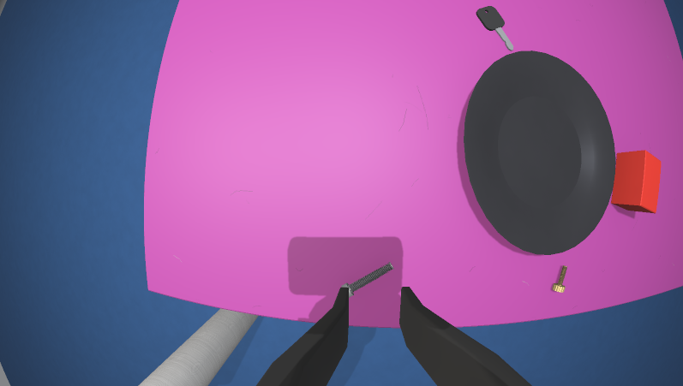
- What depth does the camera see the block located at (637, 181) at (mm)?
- About 189 mm.
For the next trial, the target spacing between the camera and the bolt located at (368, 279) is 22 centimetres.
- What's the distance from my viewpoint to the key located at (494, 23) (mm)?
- About 227 mm.
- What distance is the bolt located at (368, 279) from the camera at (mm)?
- About 233 mm.
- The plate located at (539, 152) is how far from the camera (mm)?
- About 228 mm.
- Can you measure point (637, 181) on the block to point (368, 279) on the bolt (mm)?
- About 309 mm.
